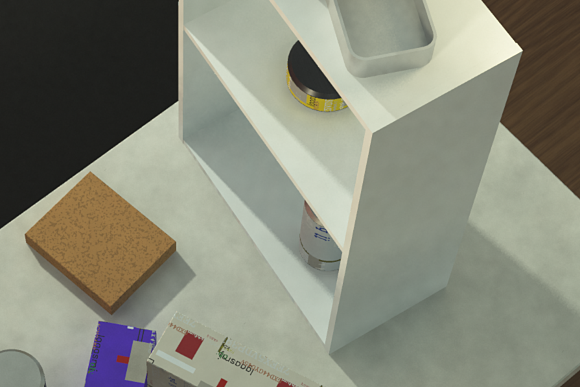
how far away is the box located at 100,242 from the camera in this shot It's about 2.14 meters away.
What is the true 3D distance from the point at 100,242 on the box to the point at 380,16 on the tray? Roughly 0.58 meters in a straight line.
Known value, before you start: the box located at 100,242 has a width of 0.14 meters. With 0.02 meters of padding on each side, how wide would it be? Going by the figure you gave, it's 0.18 meters.
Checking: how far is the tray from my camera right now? 1.65 meters.
